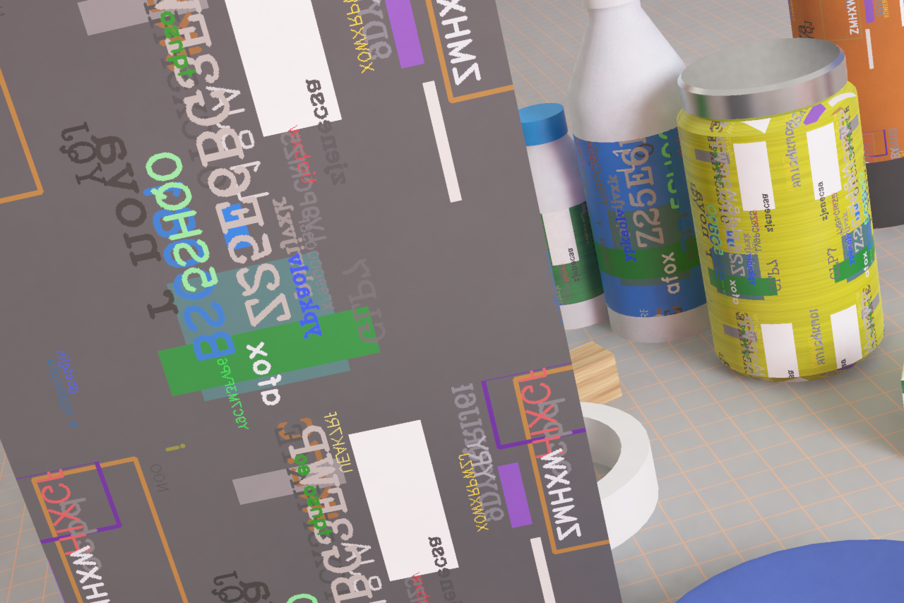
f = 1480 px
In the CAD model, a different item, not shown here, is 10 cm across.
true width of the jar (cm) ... 8
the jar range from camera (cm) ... 66.1
